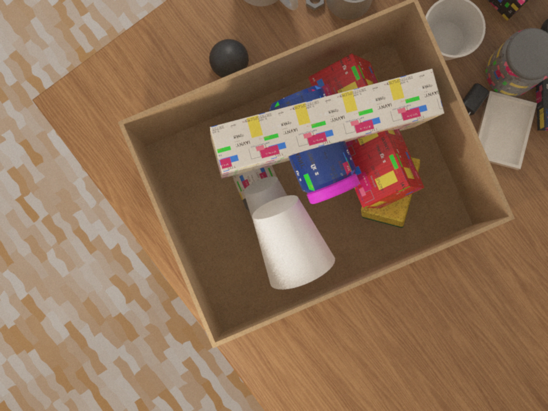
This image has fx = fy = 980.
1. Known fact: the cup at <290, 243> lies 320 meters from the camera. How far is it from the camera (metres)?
Roughly 1.22 meters. The 320 meters figure must have the wrong number or unit.
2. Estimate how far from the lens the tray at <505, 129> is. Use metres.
Around 1.43 meters
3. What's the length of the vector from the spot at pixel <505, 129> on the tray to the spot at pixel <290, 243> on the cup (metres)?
Around 0.41 meters
